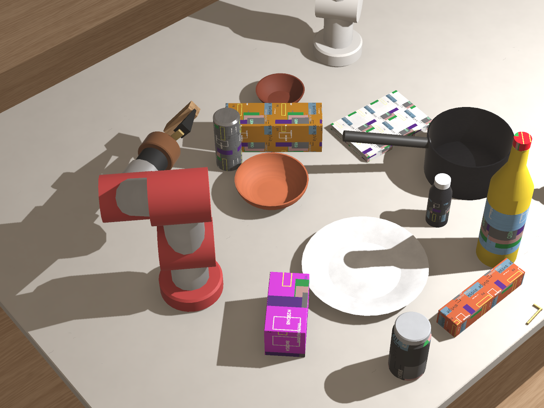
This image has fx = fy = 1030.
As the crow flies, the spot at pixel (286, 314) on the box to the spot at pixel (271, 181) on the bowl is 0.39 metres.
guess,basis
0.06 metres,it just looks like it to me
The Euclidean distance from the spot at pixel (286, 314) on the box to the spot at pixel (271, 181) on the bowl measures 0.39 metres.
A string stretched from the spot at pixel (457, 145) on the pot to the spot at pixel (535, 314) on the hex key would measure 0.44 metres.
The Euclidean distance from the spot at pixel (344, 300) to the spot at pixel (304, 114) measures 0.43 metres.
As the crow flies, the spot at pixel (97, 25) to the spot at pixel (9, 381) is 1.44 metres.
